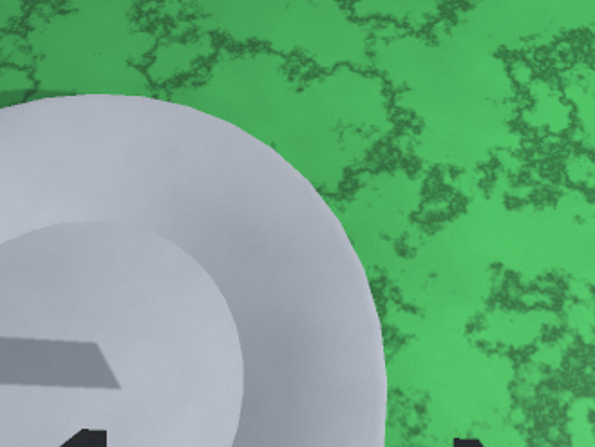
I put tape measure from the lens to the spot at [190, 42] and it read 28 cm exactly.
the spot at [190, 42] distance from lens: 28 cm
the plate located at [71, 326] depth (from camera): 22 cm
